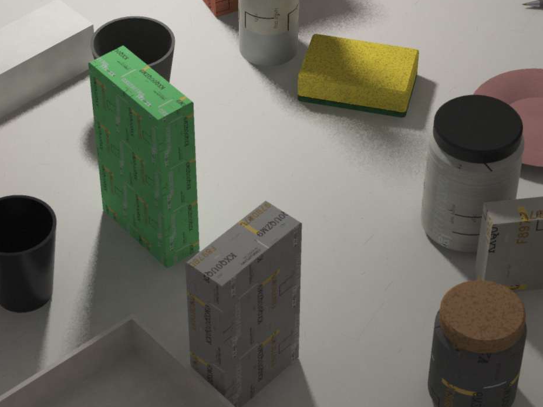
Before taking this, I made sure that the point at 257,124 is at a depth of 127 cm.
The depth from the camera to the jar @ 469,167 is 111 cm.
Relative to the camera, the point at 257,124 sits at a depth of 127 cm.
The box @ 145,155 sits 109 cm from the camera.
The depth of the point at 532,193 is 121 cm.
